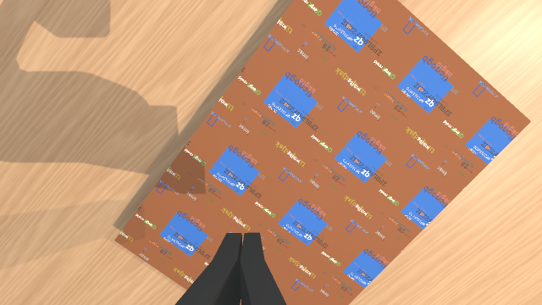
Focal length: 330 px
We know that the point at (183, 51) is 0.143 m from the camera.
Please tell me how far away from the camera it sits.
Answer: 0.143 m
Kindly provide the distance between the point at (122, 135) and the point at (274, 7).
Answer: 0.09 m
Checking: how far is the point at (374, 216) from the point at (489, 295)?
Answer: 0.082 m
